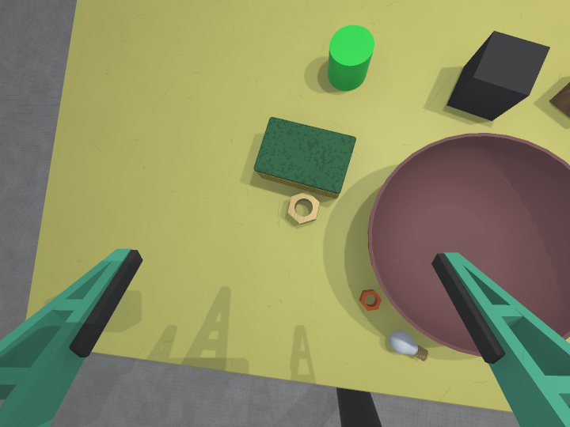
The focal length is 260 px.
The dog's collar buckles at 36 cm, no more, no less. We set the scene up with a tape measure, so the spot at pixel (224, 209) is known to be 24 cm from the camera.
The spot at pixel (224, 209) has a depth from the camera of 24 cm.
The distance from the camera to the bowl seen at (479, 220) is 21 cm.
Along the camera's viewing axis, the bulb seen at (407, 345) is 19 cm out.
